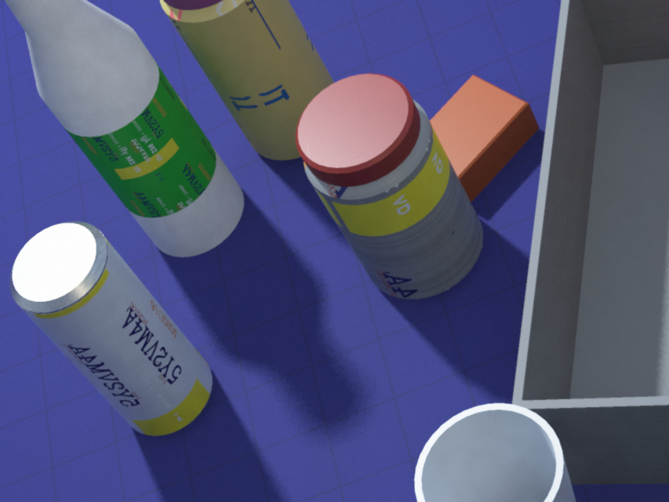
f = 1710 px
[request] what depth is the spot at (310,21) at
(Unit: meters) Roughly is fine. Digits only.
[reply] 1.06
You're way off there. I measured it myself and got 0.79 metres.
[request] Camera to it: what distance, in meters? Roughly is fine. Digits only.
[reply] 0.79
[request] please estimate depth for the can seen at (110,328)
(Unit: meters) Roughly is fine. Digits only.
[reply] 0.63
